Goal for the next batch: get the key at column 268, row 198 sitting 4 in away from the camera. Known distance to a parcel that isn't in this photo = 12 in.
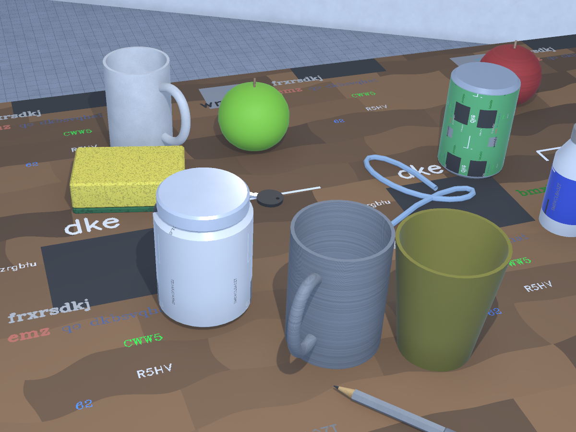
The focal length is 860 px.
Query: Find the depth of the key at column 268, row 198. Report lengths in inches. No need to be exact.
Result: Roughly 35 in from the viewpoint.
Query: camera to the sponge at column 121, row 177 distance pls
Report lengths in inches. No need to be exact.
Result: Depth: 34 in.
